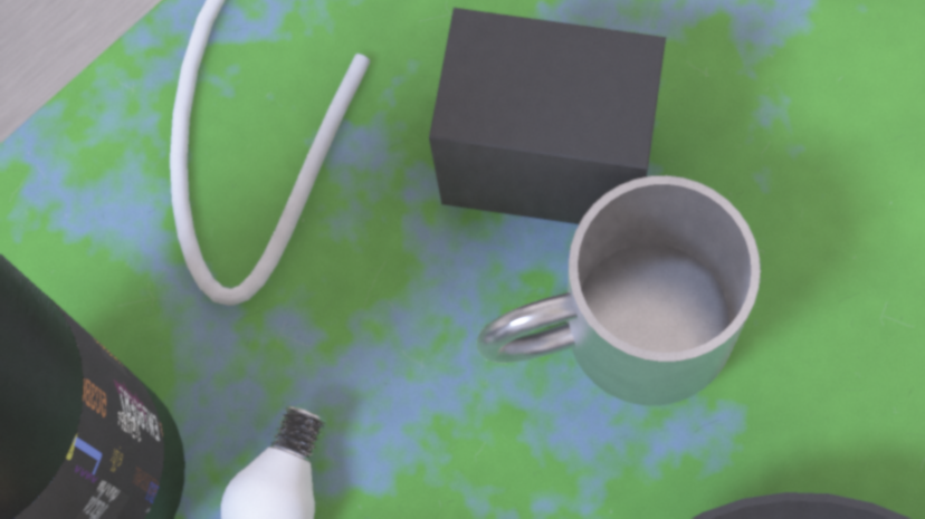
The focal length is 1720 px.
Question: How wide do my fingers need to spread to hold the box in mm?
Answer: For the box, the width is 80 millimeters.

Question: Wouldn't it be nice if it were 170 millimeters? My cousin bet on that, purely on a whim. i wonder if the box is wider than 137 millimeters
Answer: No

